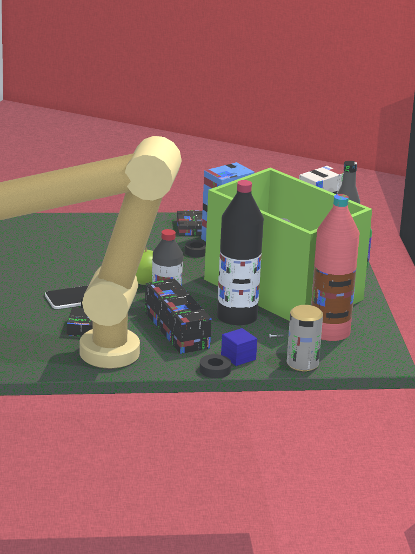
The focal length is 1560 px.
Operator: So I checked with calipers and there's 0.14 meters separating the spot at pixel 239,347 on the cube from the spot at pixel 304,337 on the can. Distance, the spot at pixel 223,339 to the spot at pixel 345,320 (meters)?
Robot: About 0.28 meters.
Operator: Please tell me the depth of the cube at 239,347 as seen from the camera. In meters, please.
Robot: About 3.27 meters.
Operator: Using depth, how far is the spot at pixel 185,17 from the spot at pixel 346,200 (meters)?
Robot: About 3.68 meters.
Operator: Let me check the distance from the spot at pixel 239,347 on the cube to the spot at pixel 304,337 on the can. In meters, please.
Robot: 0.14 meters.
